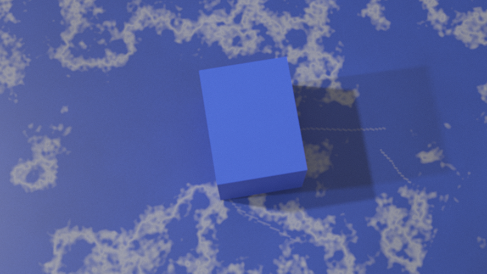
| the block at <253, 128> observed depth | 37.9 cm. |
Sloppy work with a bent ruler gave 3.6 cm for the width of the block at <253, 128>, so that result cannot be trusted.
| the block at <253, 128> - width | 3.5 cm. |
